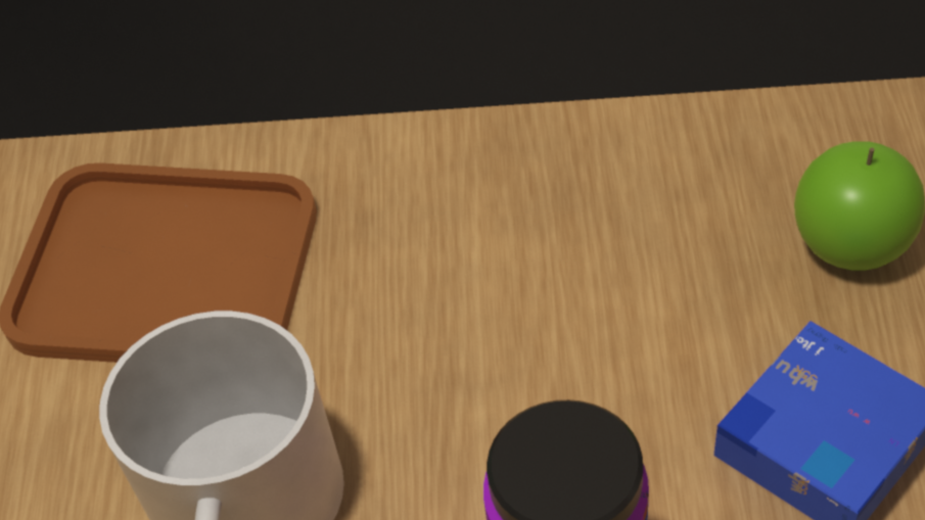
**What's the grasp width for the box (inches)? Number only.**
3.2

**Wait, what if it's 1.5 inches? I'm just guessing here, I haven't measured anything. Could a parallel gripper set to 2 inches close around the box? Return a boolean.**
false

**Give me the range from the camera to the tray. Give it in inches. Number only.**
29.1

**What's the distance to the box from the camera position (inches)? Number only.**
25.6

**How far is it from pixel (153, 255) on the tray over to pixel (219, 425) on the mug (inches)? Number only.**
4.8

